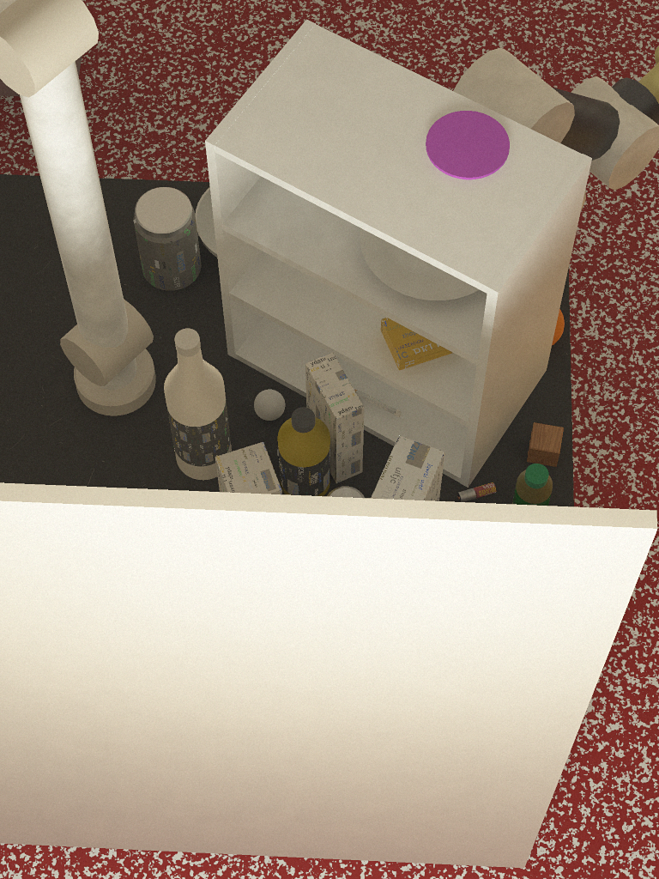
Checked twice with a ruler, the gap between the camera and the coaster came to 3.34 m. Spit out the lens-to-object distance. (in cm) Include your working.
Depth ≈ 334.0 cm (given)
No estimate is needed, so the answer is 334.0 cm.
